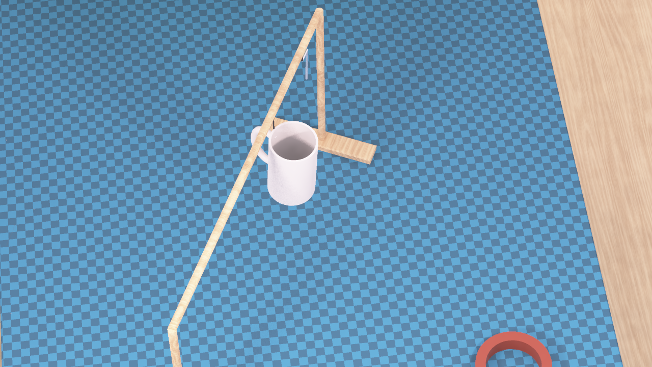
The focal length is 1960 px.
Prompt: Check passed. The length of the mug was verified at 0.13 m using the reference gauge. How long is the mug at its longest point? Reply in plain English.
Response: It's 0.13 m long.

